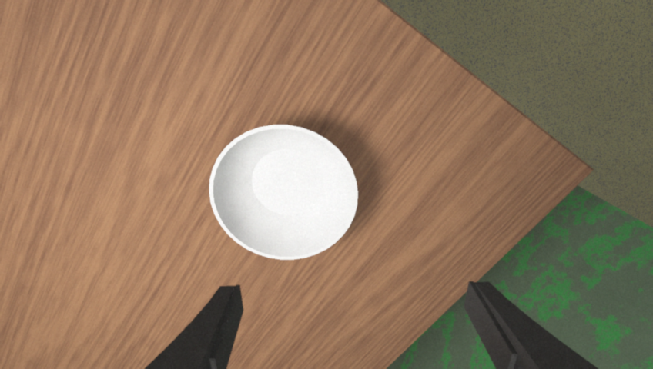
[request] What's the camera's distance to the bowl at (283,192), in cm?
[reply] About 33 cm.
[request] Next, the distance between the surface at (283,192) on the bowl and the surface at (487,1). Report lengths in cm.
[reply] About 88.4 cm.
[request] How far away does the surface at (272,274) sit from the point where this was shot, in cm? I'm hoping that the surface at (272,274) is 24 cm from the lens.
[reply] About 37.3 cm.
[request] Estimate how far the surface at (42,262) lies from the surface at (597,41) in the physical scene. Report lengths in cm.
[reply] About 129.6 cm.
